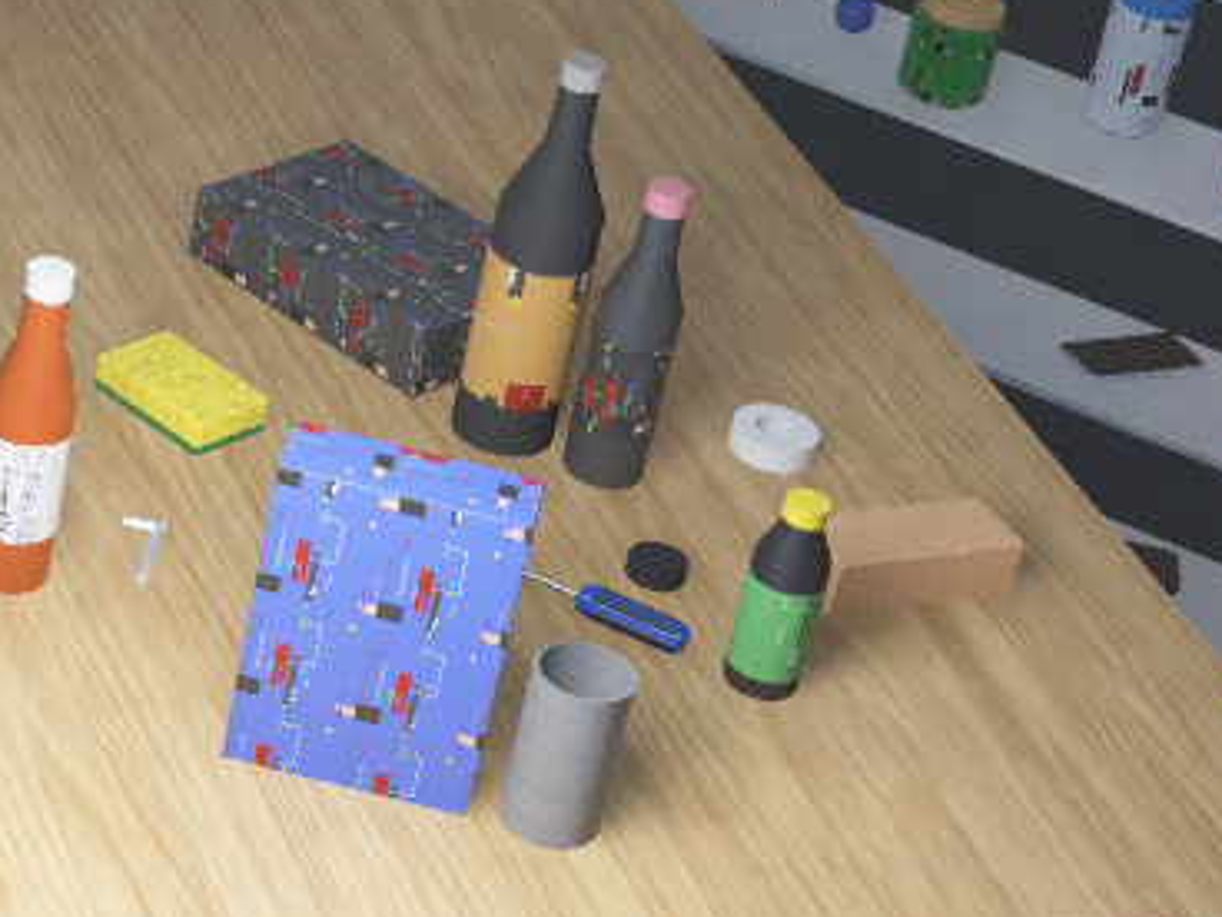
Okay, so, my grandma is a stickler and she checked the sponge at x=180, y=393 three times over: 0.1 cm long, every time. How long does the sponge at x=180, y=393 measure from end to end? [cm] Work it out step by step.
0.1 cm can't be right, so I'll go by the picture.
Distance from the camera ≈ 297.3 cm
Edge pixels: (118, 349), (244, 436)
Apparent size = sqrt((244 - 118)^2 + (436 - 349)^2) = 153 px
Focal length ≈ 4190 px
Real size = distance from the camera * apparent size / focal length = 297.3 * 153 / 4190 = 10.9 cm
